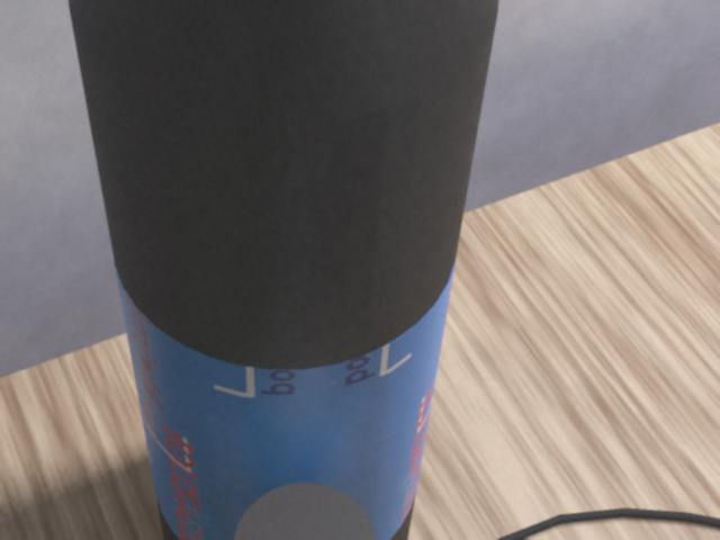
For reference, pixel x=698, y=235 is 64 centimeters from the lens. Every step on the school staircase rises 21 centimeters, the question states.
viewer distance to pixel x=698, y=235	64 centimeters
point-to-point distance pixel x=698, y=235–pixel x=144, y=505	33 centimeters
